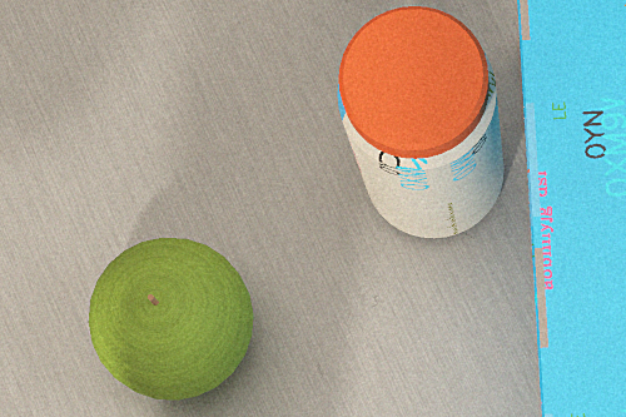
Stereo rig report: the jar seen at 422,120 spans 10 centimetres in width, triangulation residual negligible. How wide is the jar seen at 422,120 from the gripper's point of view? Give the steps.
Actual size = 10.0 cm (from the question)
There's nothing to calculate: the width is 10.0 cm.
